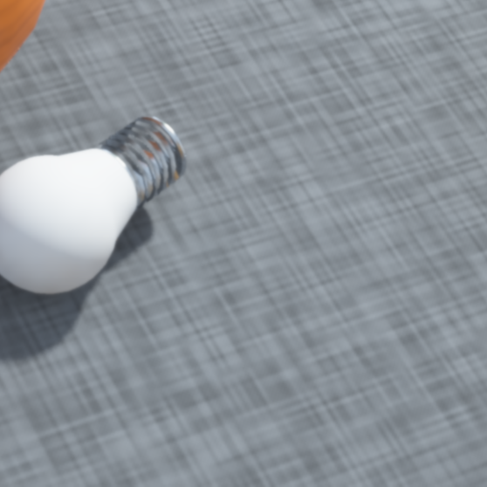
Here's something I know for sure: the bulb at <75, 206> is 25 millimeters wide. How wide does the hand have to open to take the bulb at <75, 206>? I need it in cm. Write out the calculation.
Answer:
Real size ≈ 2.5 cm (from the question)
Answer: 2.5 cm
